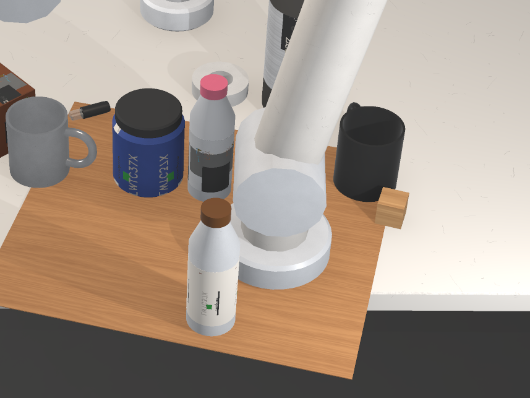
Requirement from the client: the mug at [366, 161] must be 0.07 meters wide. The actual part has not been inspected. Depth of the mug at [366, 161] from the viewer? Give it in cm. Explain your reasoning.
True size ≈ 7.2 cm
Opposite edges: (337, 148), (400, 158)
Size in pixels = √((400 − 337)² + (158 − 148)²) = 64 px
Focal length ≈ 1410 px
Depth = focal length × true size / size in pixels = 1410 × 7.2 / 64 = 158.6 cm
